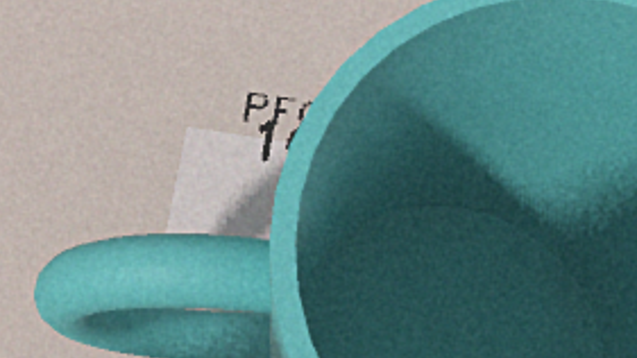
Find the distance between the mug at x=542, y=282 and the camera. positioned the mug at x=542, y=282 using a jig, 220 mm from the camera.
220 mm
